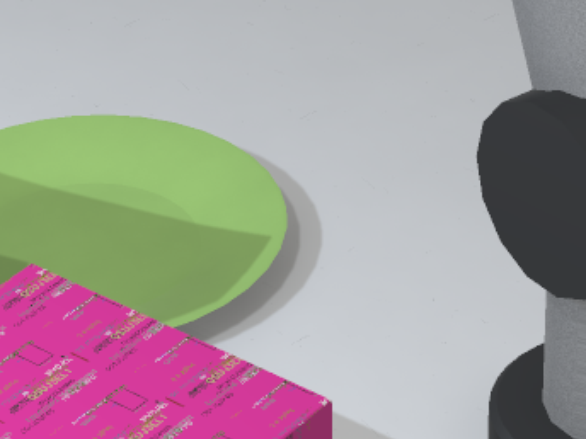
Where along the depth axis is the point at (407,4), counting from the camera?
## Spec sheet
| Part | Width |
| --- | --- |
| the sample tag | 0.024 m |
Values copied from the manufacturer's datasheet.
1.96 m
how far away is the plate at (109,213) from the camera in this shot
1.74 m
